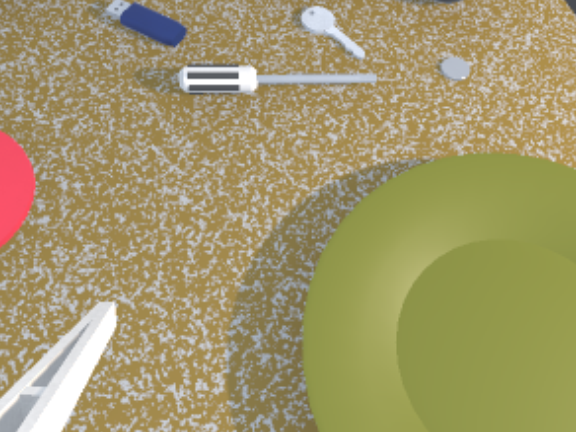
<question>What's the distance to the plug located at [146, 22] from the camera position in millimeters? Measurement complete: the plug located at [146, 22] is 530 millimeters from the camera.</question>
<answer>I'll go with the given 530 millimeters.</answer>
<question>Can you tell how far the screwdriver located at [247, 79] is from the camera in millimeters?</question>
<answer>The depth is 495 millimeters.</answer>
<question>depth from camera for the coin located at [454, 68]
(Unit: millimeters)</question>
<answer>The camera is 527 millimeters from the coin located at [454, 68].</answer>
